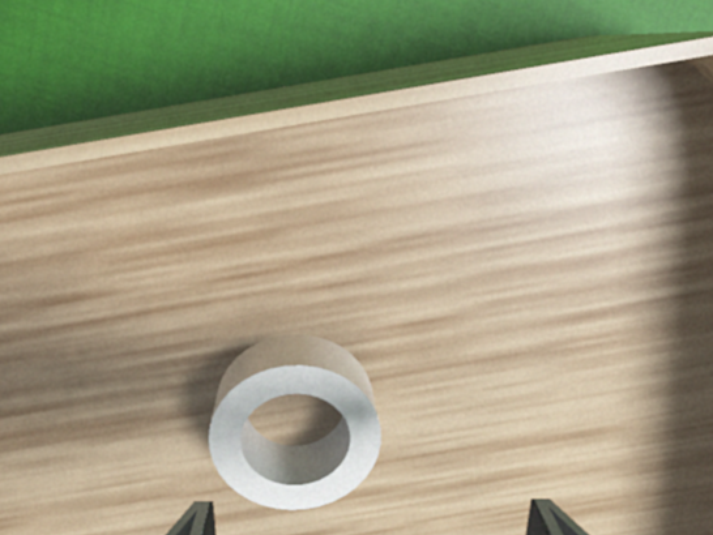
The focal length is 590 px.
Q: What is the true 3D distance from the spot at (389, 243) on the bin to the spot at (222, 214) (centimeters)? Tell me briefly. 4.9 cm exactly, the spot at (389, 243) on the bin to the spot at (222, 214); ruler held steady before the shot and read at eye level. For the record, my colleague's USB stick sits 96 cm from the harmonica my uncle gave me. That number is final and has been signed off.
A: From what you told me, 4.9 cm.
